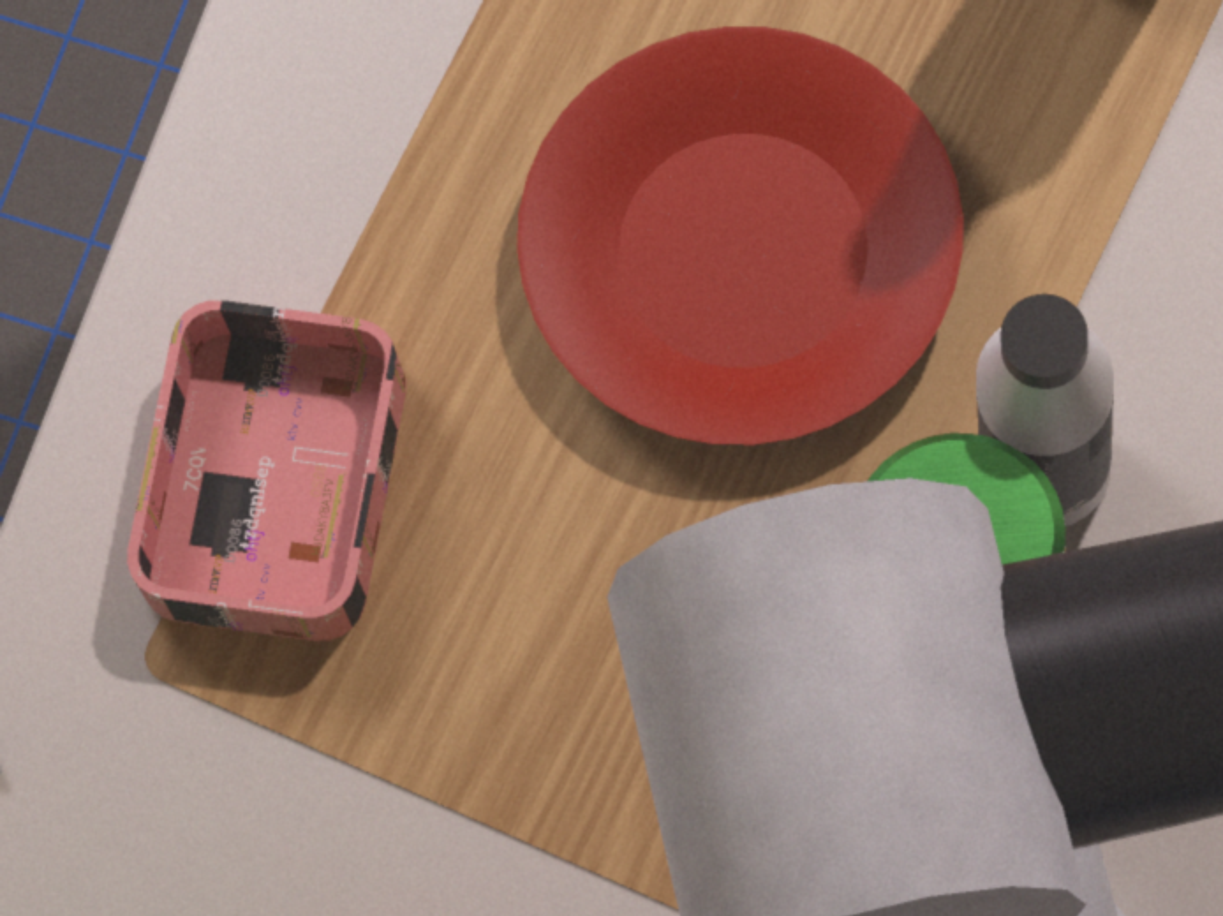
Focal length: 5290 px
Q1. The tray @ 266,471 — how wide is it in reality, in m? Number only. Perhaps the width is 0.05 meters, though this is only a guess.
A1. 0.09

